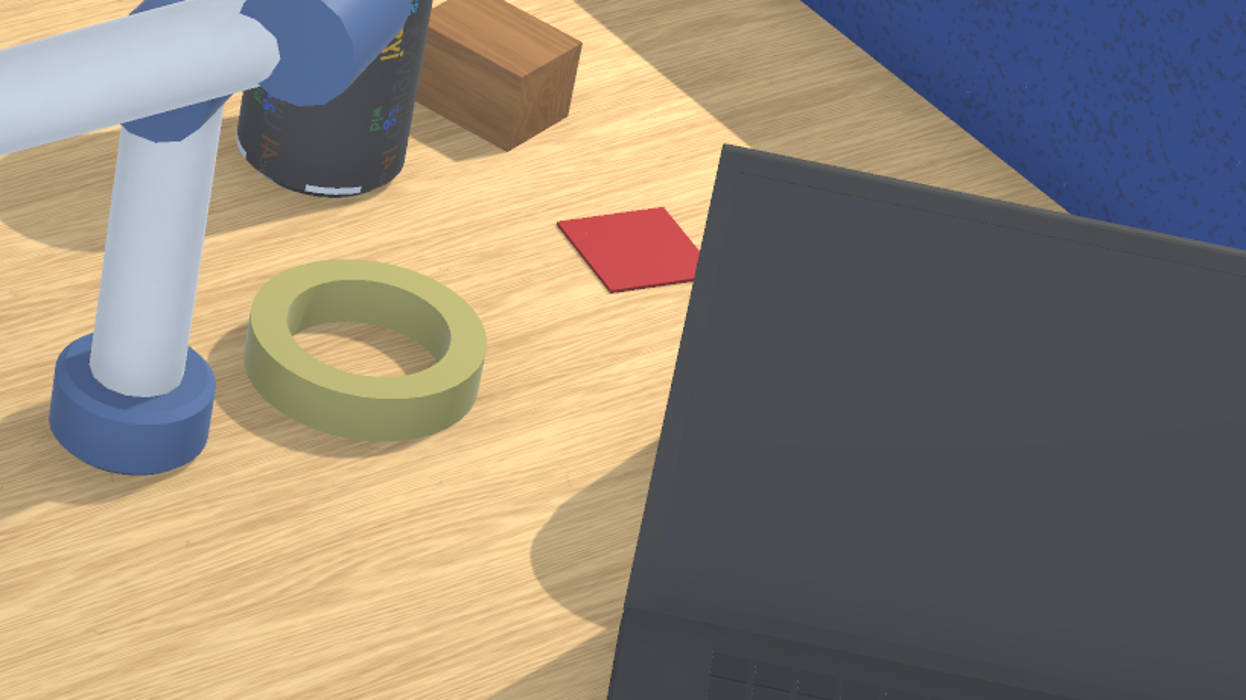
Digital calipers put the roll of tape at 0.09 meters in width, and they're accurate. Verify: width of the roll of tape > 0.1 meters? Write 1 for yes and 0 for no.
0
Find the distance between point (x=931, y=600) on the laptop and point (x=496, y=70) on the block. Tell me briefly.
I get 0.36 meters.
